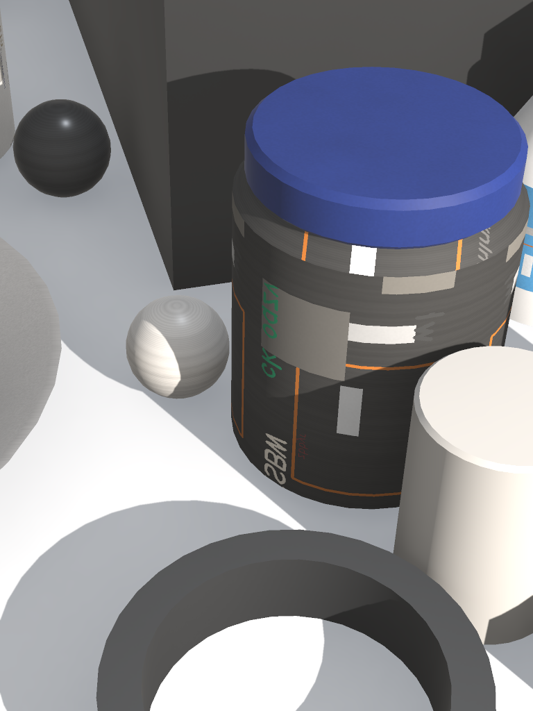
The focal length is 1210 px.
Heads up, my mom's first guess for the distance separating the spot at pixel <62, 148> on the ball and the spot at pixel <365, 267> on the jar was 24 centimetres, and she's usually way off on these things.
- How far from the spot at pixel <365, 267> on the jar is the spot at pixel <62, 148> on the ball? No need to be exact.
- around 21 centimetres
